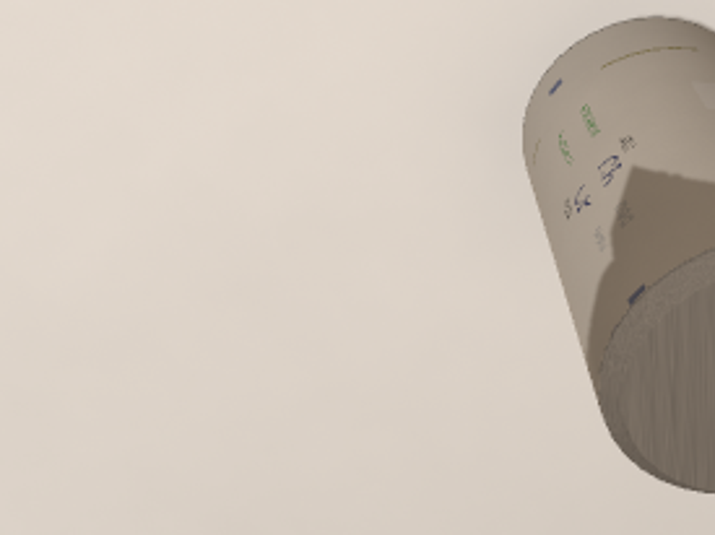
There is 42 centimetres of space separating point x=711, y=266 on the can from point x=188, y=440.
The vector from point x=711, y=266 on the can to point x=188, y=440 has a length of 42 centimetres.
